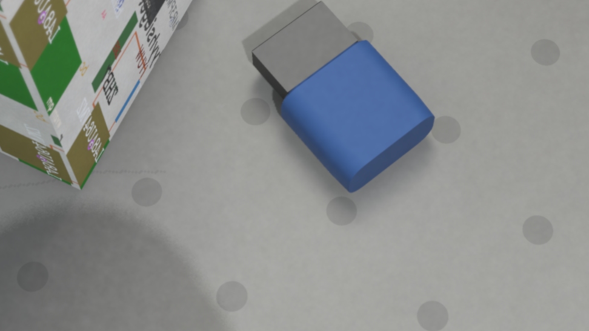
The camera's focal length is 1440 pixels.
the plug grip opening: 0.027 meters
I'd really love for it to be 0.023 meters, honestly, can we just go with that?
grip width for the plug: 0.027 meters
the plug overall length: 0.041 meters
